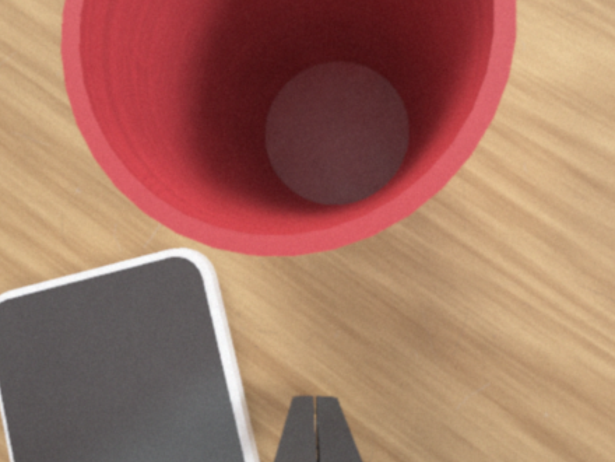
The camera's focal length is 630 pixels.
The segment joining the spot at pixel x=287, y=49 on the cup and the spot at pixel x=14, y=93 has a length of 9.4cm.
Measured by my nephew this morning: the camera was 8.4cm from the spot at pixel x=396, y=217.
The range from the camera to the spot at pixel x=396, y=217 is 8.4cm.
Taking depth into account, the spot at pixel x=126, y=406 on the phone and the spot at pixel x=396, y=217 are 12cm apart.
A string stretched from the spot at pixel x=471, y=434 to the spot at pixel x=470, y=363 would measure 1.8cm.
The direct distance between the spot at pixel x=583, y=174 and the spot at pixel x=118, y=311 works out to 13cm.
